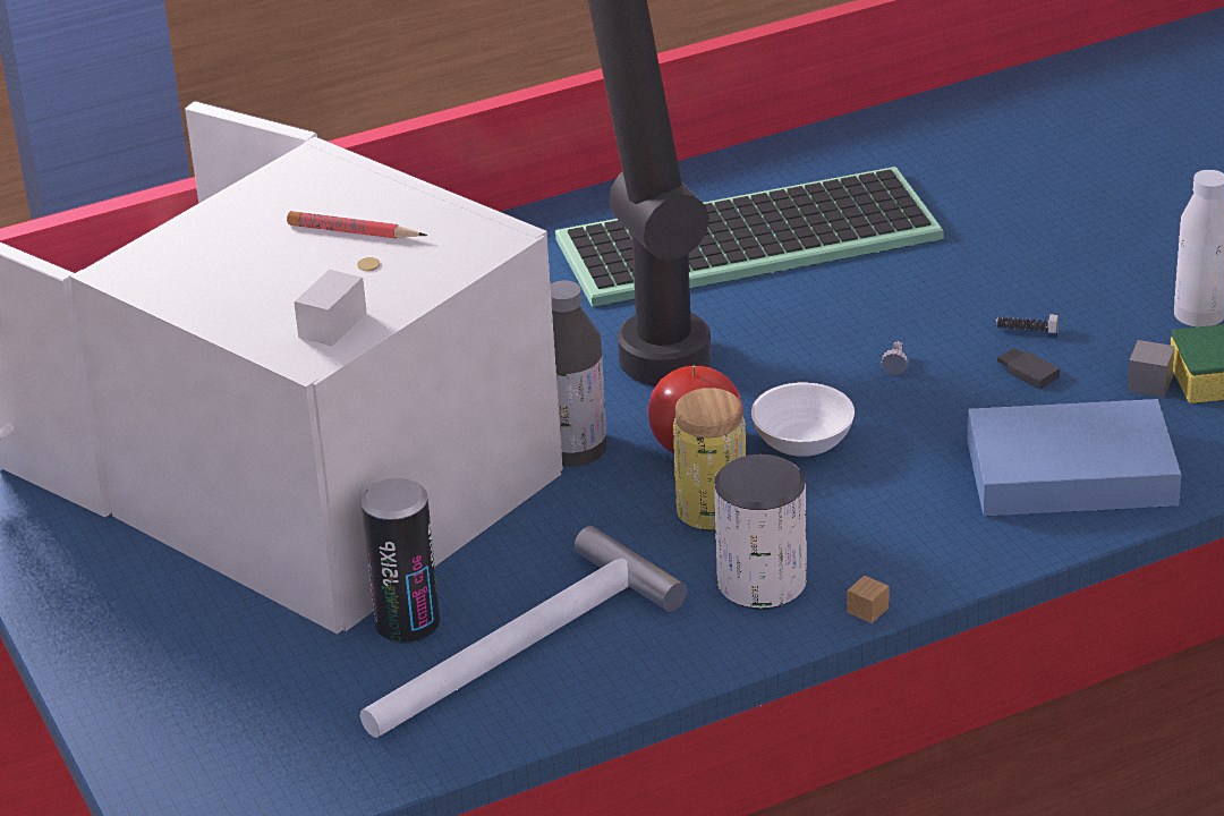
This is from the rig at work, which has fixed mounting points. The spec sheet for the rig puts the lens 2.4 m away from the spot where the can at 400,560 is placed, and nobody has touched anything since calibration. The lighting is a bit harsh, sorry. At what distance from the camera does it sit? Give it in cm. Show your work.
Distance = 240.0 cm (from the question)
There's nothing to calculate: the depth is 240.0 cm.
